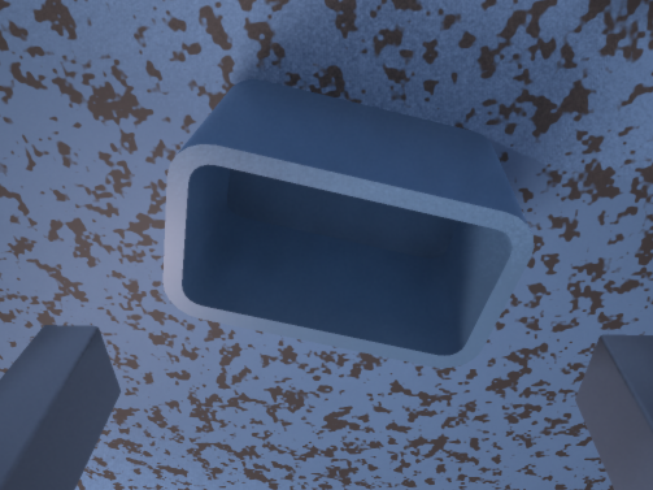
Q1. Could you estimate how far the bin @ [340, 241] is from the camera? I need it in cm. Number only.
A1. 18.3

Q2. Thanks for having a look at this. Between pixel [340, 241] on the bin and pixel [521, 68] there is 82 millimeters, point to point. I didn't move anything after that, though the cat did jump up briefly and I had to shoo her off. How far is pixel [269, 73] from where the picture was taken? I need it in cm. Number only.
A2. 15.5

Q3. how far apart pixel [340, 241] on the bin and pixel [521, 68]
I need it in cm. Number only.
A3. 8.2

